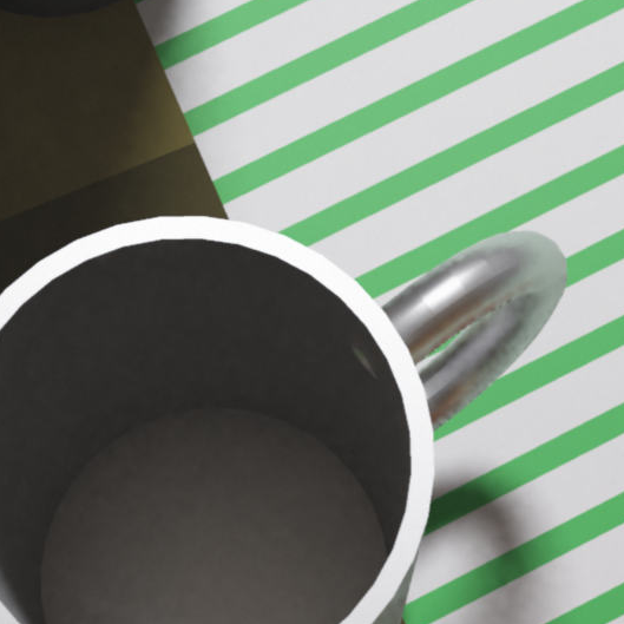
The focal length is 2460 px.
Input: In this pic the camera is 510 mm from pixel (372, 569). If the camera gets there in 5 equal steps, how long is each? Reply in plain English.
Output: It works out to 102 mm.
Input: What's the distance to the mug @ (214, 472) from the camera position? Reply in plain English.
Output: The z-distance from the camera to the mug @ (214, 472) is 515 mm.
